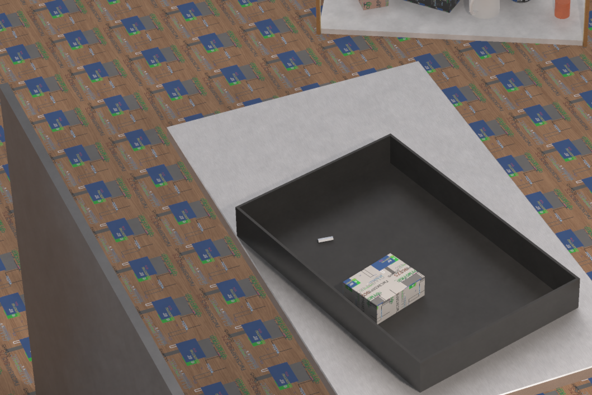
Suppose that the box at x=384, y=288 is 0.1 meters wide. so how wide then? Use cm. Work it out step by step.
Actual size = 10.0 cm (as stated)
No estimate is needed, so the answer is 10.0 cm.
